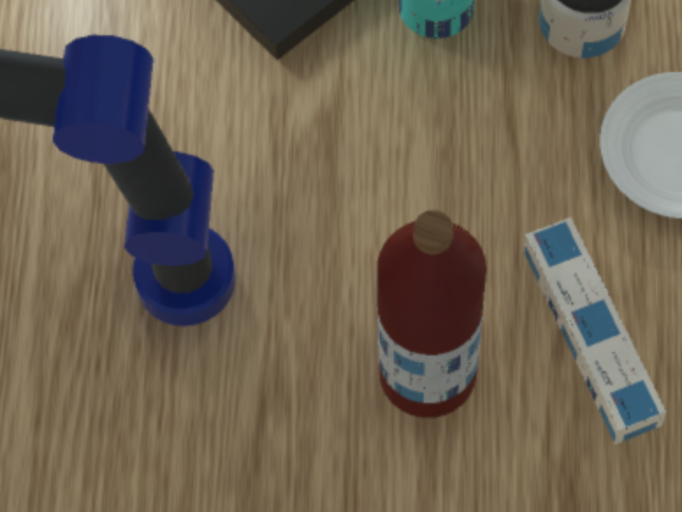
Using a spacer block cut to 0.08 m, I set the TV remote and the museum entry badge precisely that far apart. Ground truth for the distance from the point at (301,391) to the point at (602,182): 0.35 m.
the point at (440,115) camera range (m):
1.99
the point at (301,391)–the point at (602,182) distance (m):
0.35
